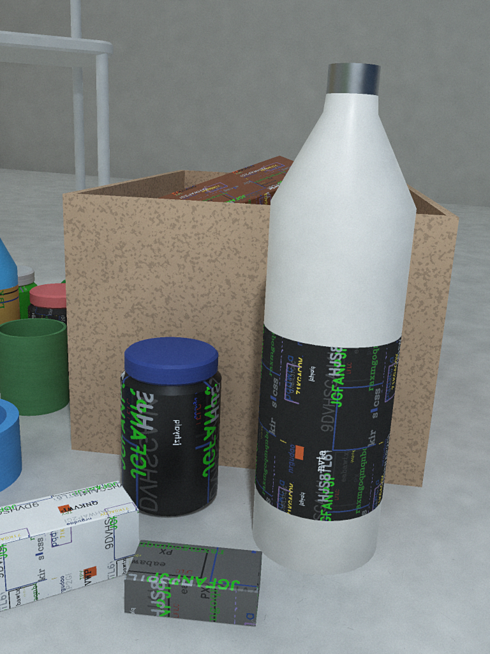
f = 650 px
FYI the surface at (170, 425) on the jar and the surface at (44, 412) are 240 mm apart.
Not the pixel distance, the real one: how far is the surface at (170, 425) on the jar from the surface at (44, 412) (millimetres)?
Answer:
240 mm
